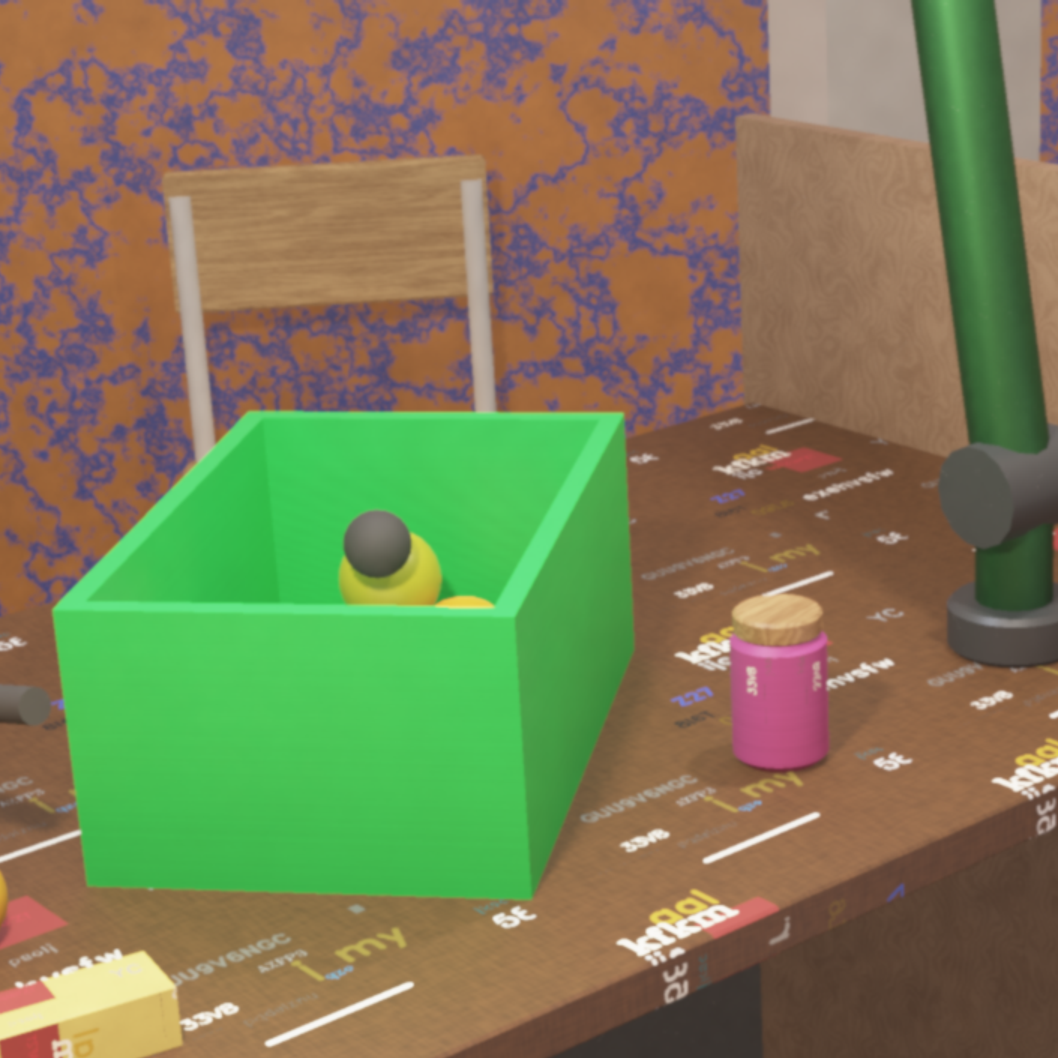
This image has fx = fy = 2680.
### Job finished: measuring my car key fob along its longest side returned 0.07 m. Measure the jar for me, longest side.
~0.11 m

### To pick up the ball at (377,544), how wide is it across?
~0.04 m

